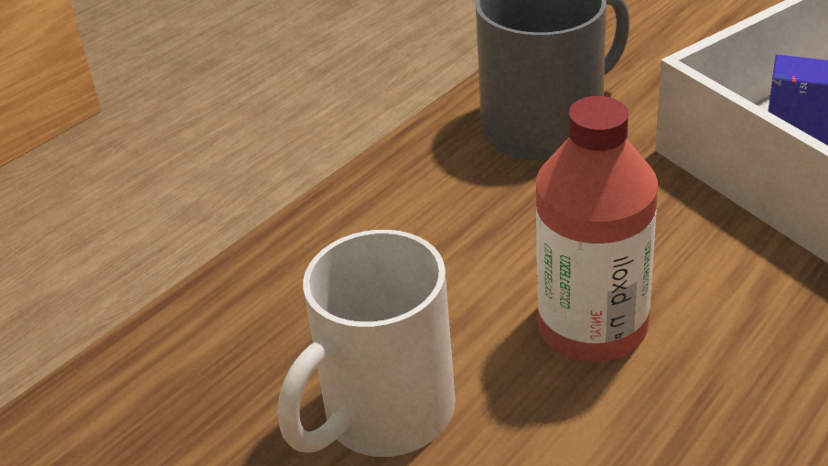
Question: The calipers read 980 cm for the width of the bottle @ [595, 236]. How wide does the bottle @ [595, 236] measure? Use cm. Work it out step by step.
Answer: 980 cm can't be right, so I'll go by the picture.
Depth ≈ 59.0 cm
Edge pixels: (536, 228), (654, 228)
Apparent size = 654 - 536 = 118 px
Focal length ≈ 1120 px
True size = depth * apparent size / focal length = 59.0 * 118 / 1120 = 6.2 cm
